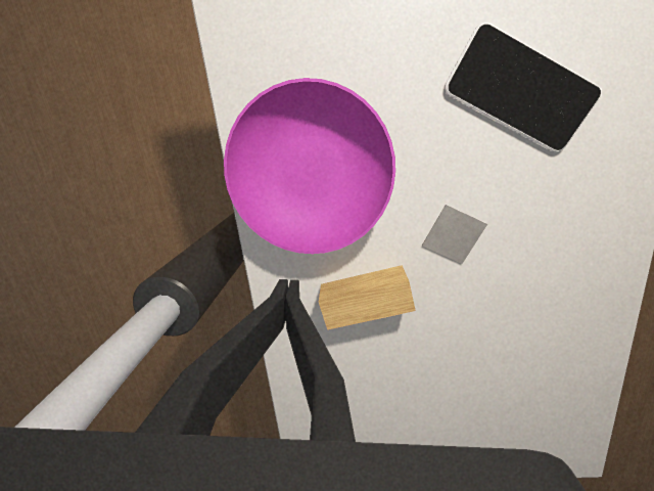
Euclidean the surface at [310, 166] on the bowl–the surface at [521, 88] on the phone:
0.238 metres
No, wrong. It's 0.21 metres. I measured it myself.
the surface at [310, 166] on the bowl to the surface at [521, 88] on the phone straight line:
0.21 metres
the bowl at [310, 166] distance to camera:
0.34 metres
